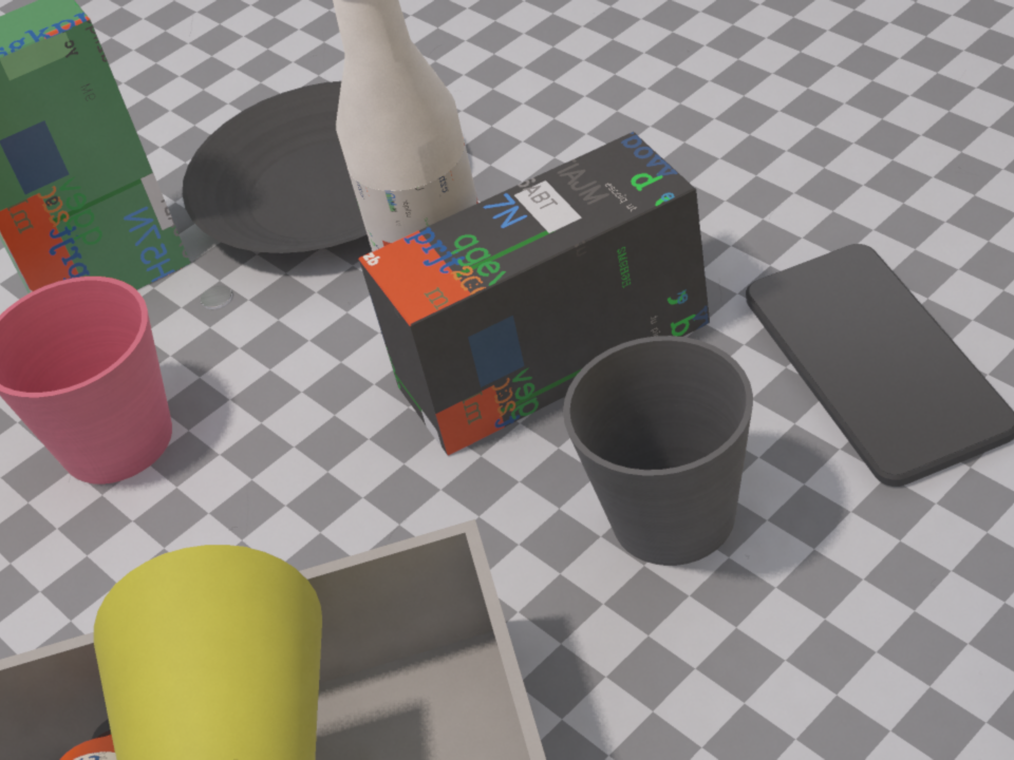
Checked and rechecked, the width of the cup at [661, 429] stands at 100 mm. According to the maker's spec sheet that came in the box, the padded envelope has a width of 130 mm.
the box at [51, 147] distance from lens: 1078 mm.
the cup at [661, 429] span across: 100 mm.
